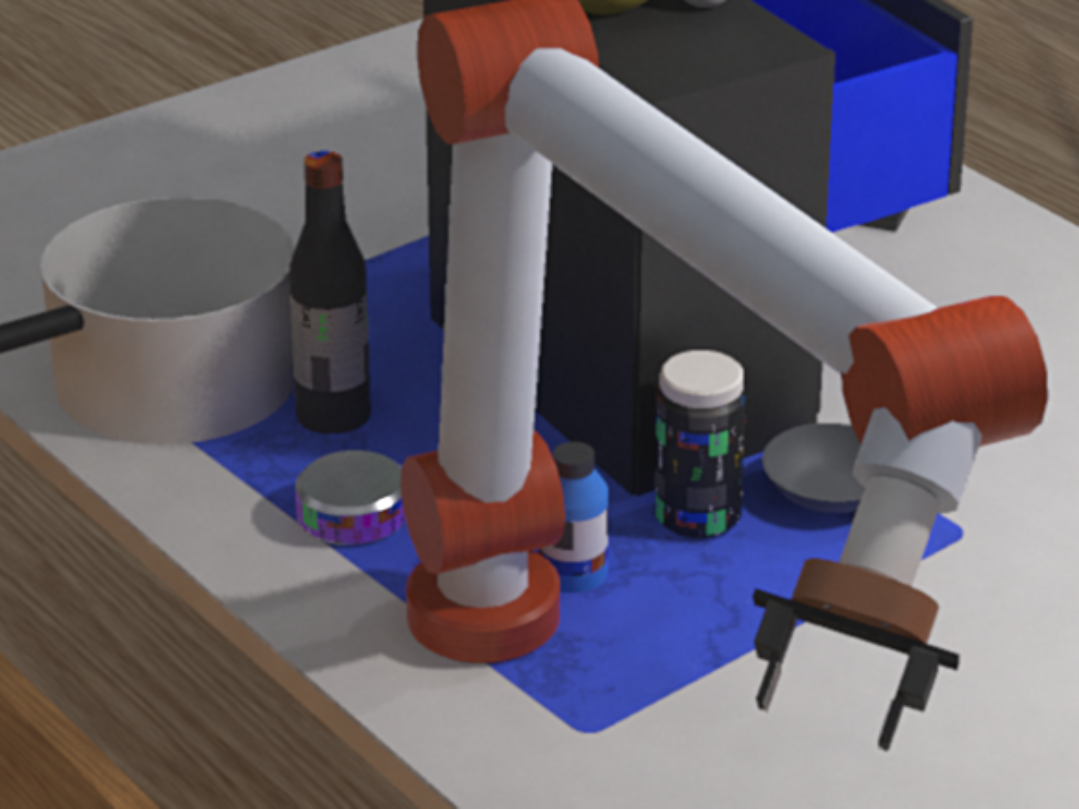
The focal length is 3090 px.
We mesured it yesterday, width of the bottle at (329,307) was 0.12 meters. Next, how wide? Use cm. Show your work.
Real size = 12.0 cm (your figure)
So the width is 12.0 cm.
